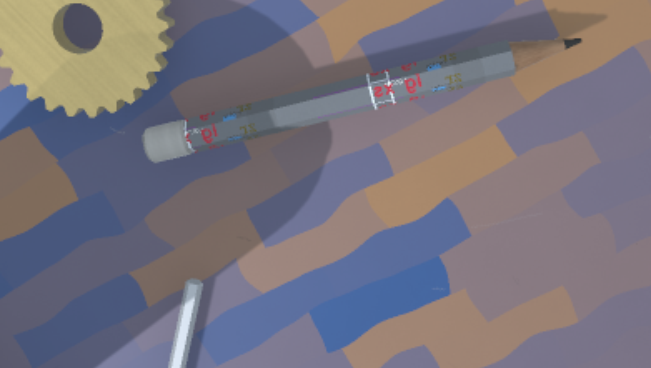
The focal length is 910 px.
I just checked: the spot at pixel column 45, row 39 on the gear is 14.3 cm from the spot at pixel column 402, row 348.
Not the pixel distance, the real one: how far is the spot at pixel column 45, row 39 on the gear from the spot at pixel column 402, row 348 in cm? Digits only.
14.3
